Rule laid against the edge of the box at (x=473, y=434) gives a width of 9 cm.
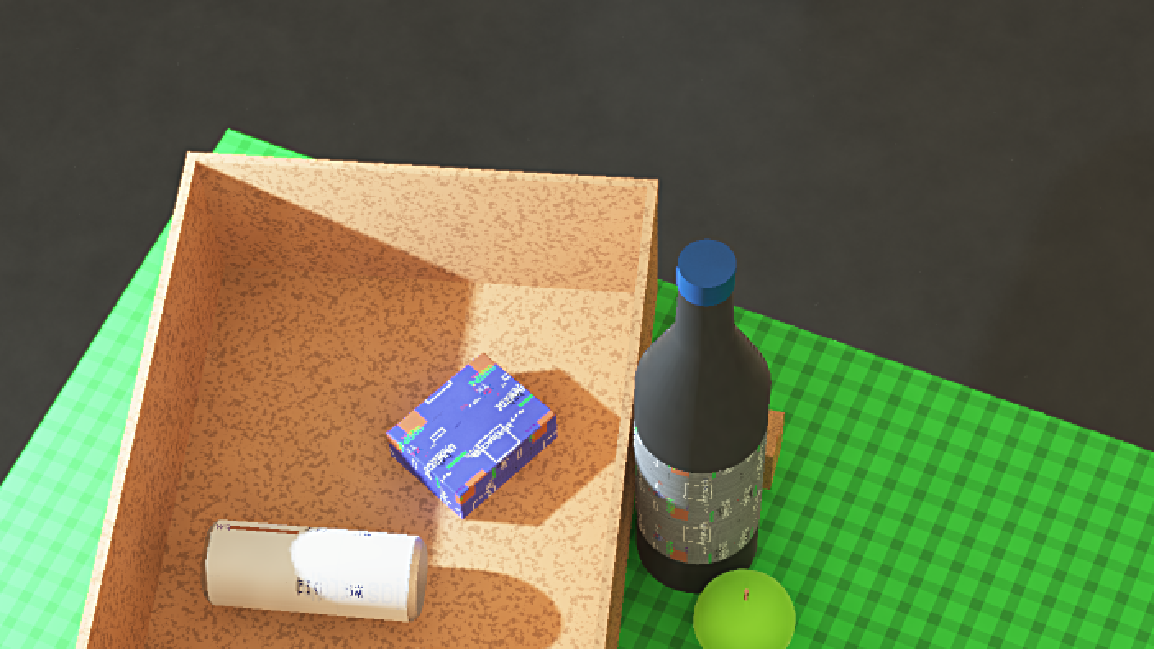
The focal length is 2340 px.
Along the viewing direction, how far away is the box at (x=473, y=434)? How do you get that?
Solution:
Actual span = 9.0 cm (as stated)
Opposite edges: (419, 480), (525, 389)
Span in pixels = sqrt((525 - 419)**2 + (480 - 389)**2) = 140 px
Distance from the camera = focal length * actual span / span in pixels = 2340 * 9.0 / 140 = 150.4 cm
